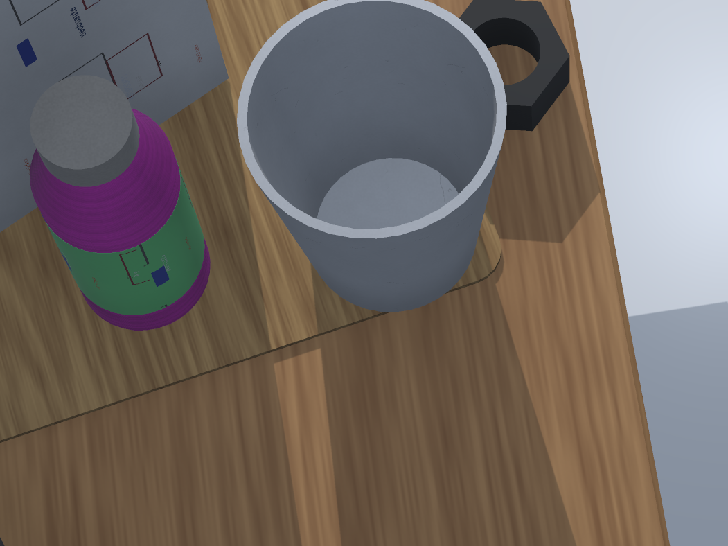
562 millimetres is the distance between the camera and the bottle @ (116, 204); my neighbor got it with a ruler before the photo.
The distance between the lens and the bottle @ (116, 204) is 562 millimetres.
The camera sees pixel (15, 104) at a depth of 590 millimetres.
